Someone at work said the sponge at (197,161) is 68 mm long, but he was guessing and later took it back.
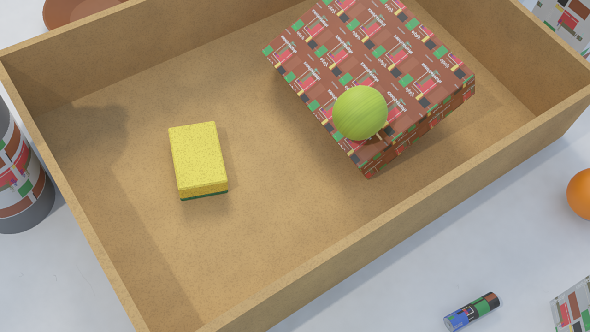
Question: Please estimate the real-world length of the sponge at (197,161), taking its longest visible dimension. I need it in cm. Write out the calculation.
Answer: Depth ≈ 69.4 cm
Edge pixels: (192, 124), (205, 196)
Apparent size = sqrt((205 - 192)^2 + (196 - 124)^2) = 73 px
Focal length ≈ 570 px
True size = depth * apparent size / focal length = 69.4 * 73 / 570 = 8.9 cm
